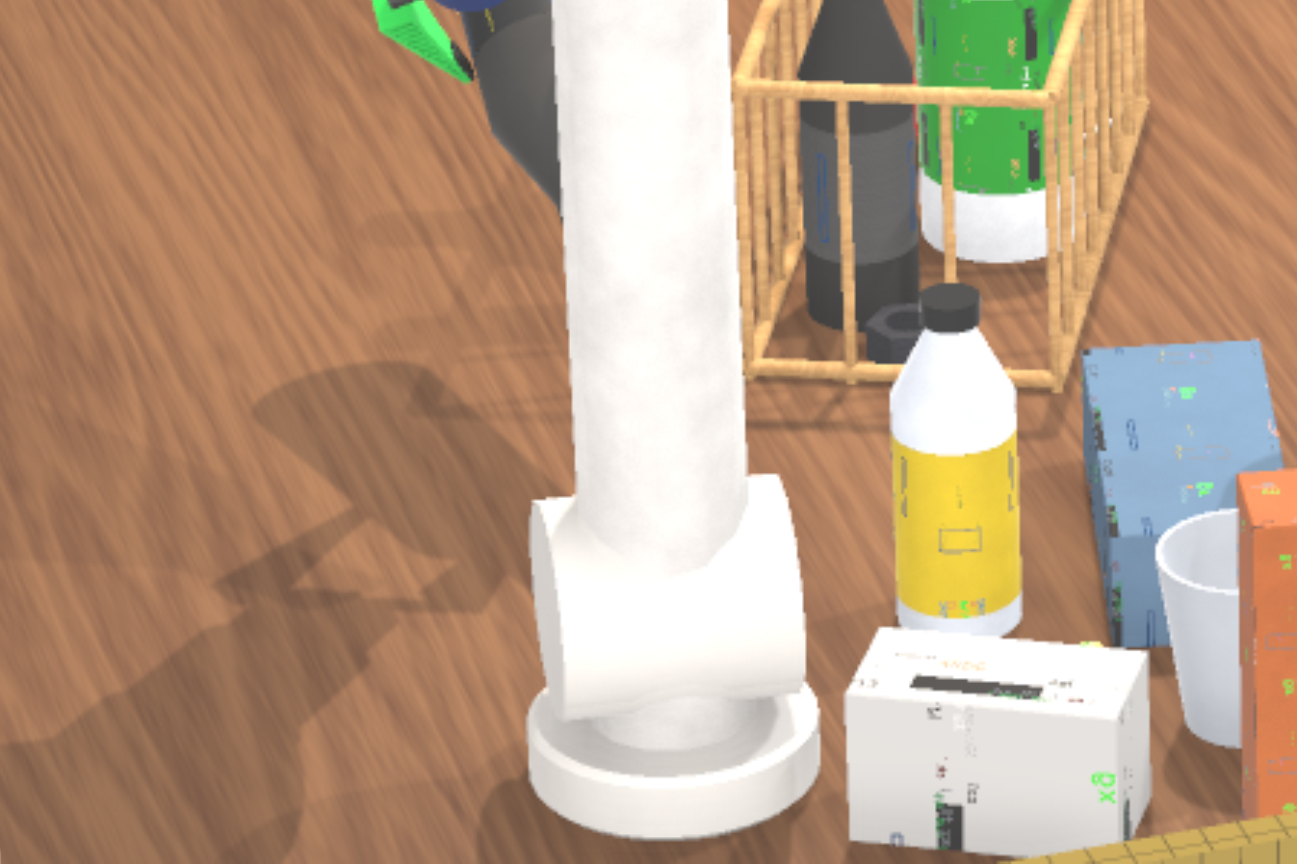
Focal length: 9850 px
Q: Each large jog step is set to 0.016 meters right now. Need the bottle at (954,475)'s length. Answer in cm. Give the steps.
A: Distance ~ 483.2 cm
Opposite edges: (948, 284), (960, 630)
Size in pixels = sqrt((960 - 948)**2 + (630 - 284)**2) = 346 px
True size = distance * size in pixels / focal length = 483.2 * 346 / 9850 = 17.0 cm
